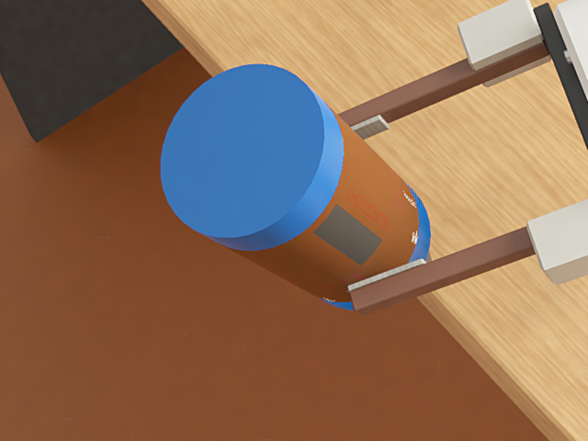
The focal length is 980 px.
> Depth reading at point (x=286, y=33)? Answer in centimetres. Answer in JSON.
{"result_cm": 65.4}
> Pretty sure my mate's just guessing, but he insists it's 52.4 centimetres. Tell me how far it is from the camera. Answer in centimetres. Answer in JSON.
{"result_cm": 65.4}
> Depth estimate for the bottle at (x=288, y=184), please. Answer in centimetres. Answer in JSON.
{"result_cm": 29.2}
